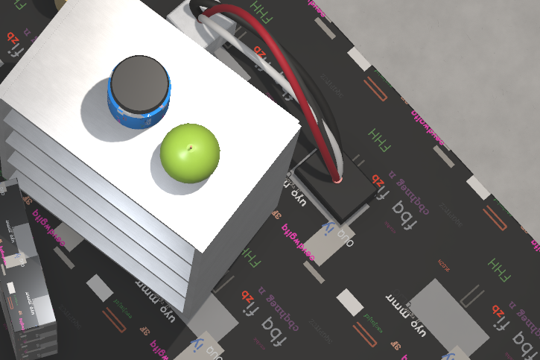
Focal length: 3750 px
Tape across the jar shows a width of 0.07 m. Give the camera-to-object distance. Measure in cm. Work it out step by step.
True span ≈ 7.0 cm (as stated)
Edge pixels: (107, 92), (170, 92)
Span in the image = 170 - 107 = 63 px
Distance from the camera = focal length · true span / span in the image = 3750 · 7.0 / 63 = 416.7 cm
